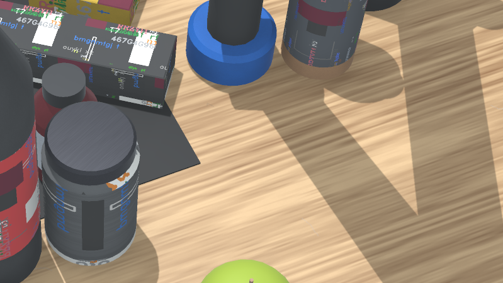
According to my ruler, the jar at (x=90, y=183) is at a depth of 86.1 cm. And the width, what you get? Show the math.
Depth = 86.1 cm, as given
Endpoints: (42, 183), (138, 183)
Size in the image = 138 - 42 = 96 px
Focal length ~ 1310 px
Real size = depth * size in the image / focal length = 86.1 * 96 / 1310 = 6.3 cm
